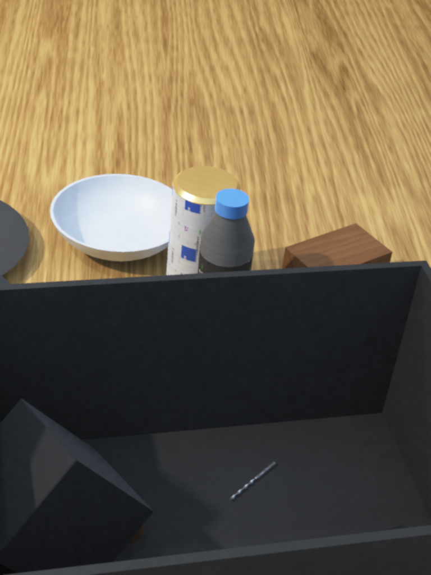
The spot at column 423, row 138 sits 131.4 centimeters from the camera.
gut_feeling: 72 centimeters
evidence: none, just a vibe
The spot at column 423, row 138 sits 131.4 centimeters from the camera.
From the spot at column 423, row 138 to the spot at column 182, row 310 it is 65.2 centimeters.
